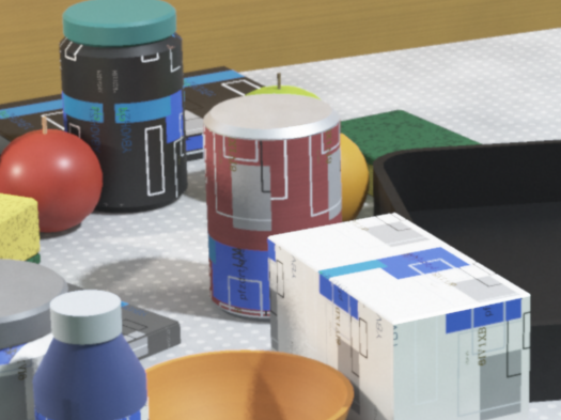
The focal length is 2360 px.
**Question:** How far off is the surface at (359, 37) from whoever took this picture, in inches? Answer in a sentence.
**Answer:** I'd say 75.6 inches.

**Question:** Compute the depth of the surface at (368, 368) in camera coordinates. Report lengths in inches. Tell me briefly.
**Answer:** Close to 43.2 inches.

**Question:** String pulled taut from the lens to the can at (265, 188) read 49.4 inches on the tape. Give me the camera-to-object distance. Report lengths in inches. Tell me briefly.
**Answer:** Depth: 49.4 inches.

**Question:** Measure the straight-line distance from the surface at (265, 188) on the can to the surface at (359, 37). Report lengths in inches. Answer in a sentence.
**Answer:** I get 26.8 inches.

